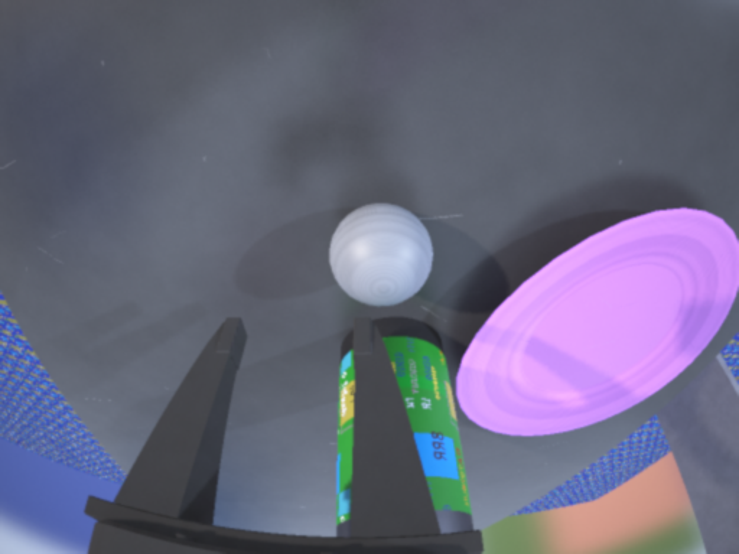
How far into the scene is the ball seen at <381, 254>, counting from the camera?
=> 13.7 cm
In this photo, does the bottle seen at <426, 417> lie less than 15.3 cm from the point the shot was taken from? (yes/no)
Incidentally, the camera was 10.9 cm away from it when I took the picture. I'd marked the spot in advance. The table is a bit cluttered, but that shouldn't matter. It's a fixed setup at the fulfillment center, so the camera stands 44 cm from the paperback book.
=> yes
